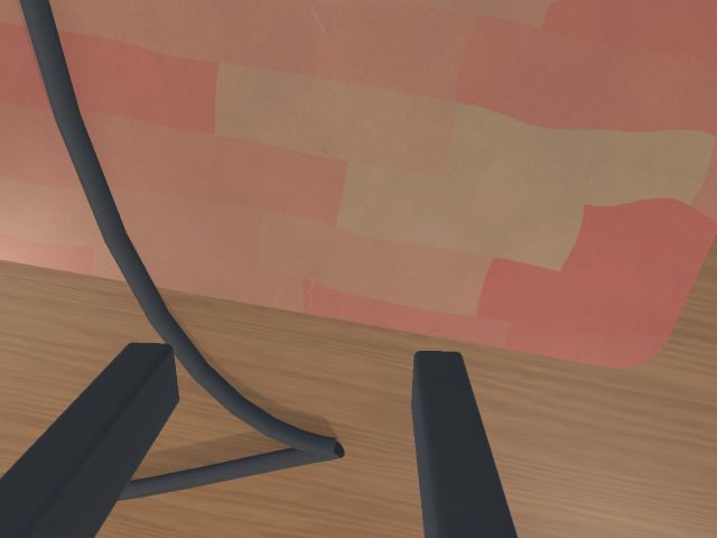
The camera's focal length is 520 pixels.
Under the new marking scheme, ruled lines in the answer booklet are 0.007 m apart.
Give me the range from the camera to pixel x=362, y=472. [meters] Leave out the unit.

0.169

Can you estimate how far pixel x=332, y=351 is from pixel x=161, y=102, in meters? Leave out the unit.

0.081

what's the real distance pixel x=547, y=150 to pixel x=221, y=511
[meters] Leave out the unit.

0.156

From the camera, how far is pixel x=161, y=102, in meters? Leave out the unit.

0.128

